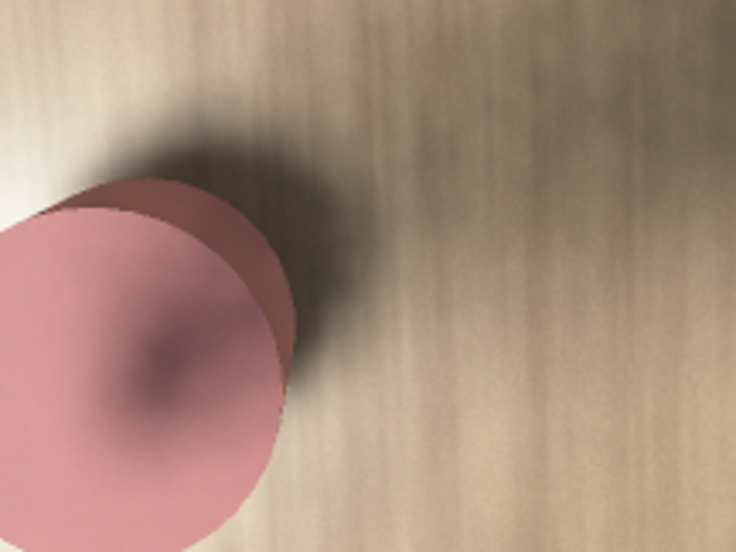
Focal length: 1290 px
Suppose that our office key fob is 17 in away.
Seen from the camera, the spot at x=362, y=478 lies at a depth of 9 in.
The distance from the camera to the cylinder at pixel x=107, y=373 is 7 in.
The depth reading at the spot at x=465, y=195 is 9 in.
